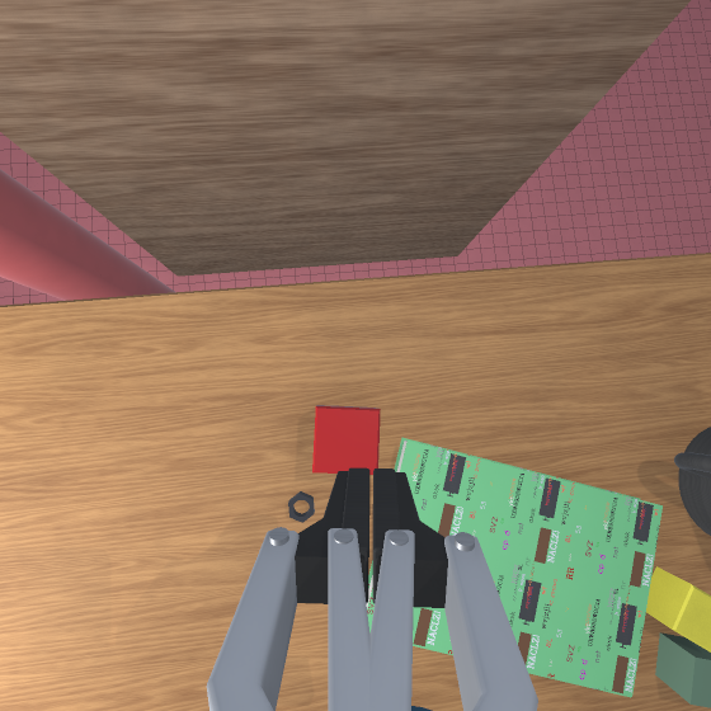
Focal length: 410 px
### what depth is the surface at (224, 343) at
284 mm.

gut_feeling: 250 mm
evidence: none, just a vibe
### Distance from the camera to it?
284 mm.

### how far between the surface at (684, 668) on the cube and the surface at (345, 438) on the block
262 mm.

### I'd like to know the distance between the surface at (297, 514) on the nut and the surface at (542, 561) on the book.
160 mm.

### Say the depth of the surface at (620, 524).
268 mm.

